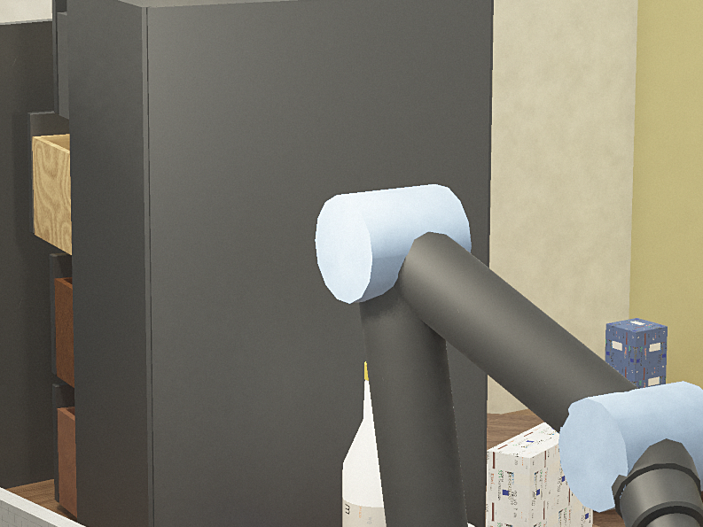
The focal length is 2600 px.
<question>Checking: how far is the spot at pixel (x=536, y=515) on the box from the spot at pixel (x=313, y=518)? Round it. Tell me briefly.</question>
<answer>Approximately 0.3m.</answer>
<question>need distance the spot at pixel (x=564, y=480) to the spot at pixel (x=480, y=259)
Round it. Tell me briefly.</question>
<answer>About 0.3m apart.</answer>
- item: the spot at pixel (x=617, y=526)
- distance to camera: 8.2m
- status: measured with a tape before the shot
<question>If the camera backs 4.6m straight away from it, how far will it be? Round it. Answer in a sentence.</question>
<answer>Going by the figure you gave, it's 12.8m.</answer>
